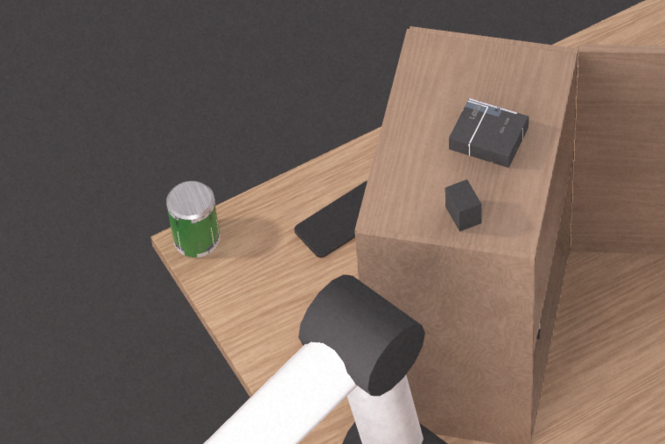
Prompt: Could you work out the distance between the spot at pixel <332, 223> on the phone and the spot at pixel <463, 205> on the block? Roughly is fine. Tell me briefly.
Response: 0.7m

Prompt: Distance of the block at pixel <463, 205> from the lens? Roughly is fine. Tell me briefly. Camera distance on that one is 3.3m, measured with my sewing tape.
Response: It's 3.3m, as stated.

